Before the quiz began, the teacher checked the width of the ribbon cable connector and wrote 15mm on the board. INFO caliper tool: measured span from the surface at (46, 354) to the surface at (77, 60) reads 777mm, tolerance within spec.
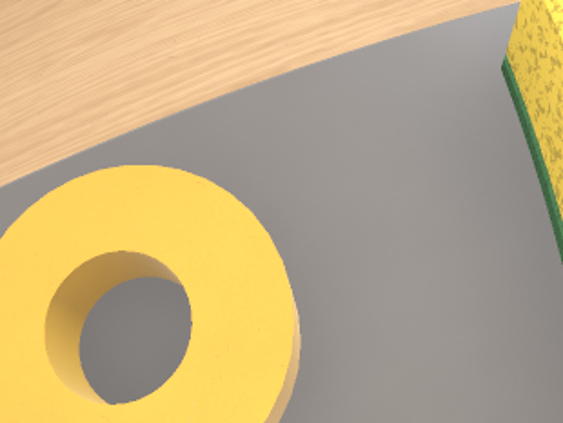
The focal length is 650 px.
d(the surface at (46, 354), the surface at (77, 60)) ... 777mm.
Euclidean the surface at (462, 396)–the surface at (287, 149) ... 55mm.
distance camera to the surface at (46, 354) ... 98mm.
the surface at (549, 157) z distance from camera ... 109mm.
